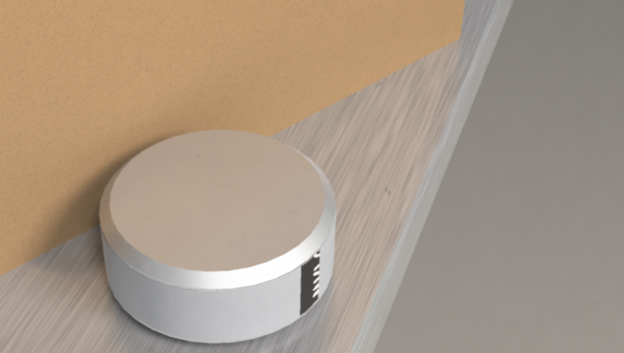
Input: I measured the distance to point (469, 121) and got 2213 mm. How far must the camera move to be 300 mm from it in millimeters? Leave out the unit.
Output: 1913
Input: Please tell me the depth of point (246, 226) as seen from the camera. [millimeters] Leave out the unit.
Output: 520
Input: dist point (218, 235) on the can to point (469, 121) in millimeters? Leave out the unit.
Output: 1736
